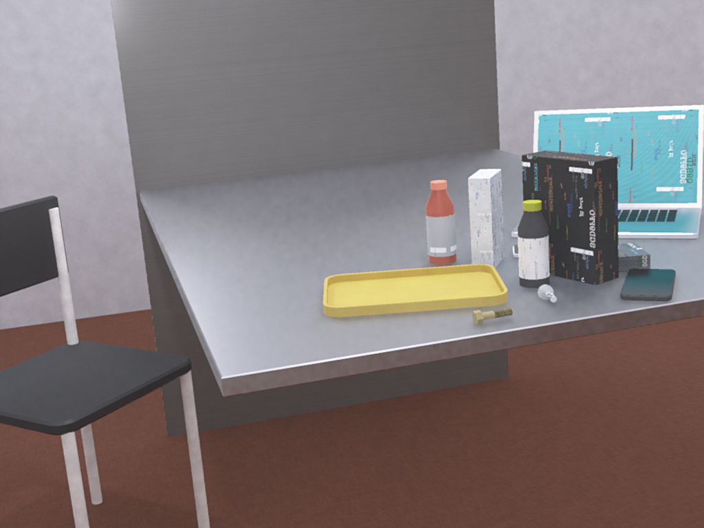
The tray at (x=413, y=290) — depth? 1.69 m.
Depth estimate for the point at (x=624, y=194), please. 2.16 m.
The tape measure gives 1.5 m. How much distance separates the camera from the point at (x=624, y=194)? 1.5 m.
